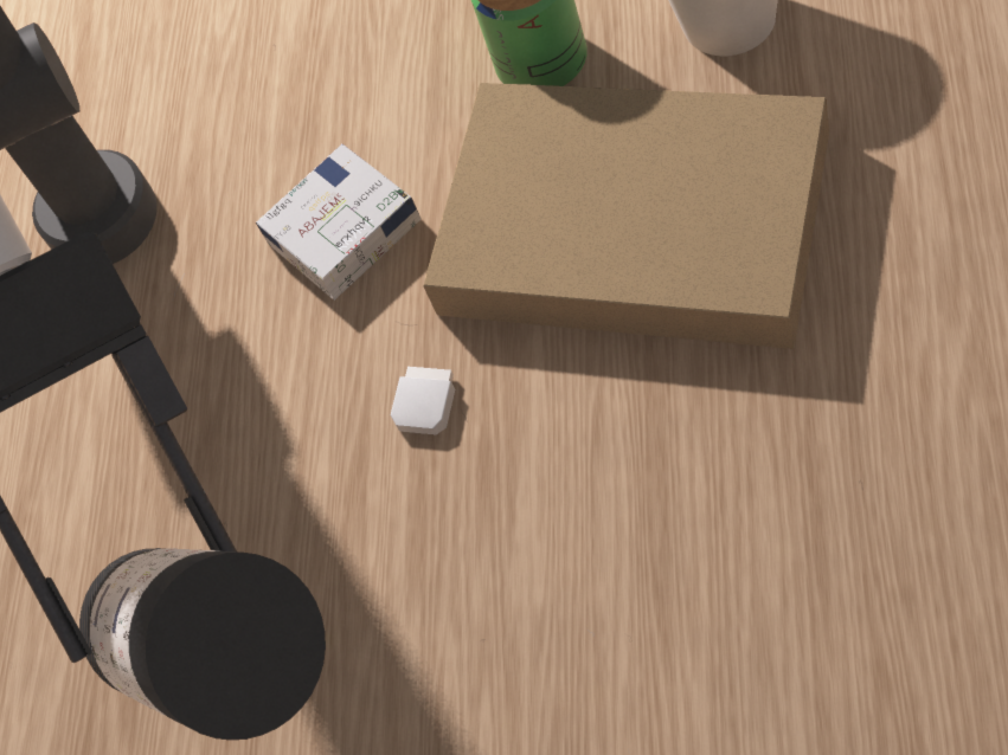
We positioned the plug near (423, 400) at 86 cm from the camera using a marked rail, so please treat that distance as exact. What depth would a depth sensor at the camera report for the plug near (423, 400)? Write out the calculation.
Distance ≈ 86.0 cm (your figure)
Answer: 86.0 cm
